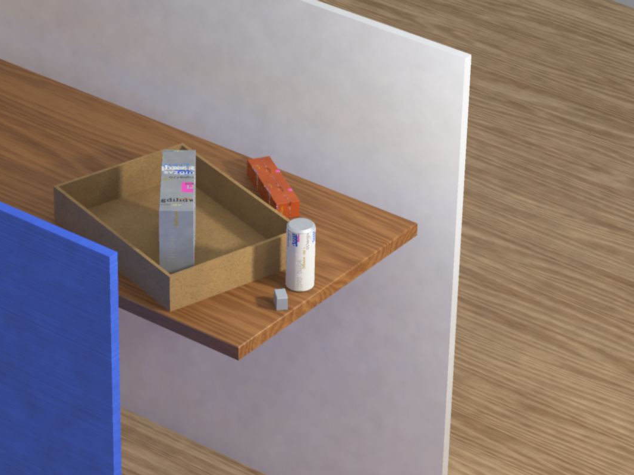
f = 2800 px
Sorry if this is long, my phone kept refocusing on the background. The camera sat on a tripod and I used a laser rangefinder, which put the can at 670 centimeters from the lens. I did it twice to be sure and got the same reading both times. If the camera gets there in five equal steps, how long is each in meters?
1.34
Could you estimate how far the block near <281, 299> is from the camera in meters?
6.67
